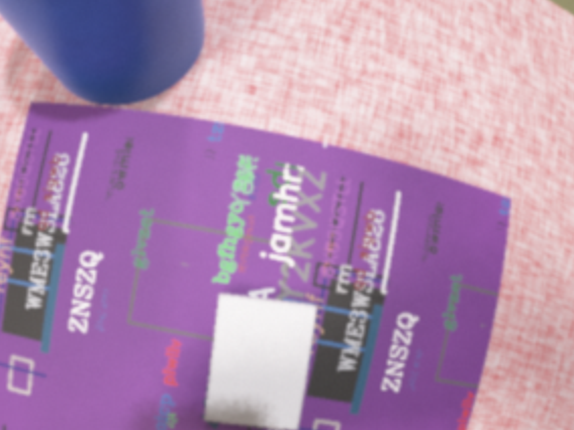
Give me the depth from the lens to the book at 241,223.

19 centimeters

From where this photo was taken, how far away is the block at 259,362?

16.4 centimeters

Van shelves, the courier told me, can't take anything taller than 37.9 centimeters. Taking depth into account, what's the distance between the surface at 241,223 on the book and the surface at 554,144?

20.1 centimeters

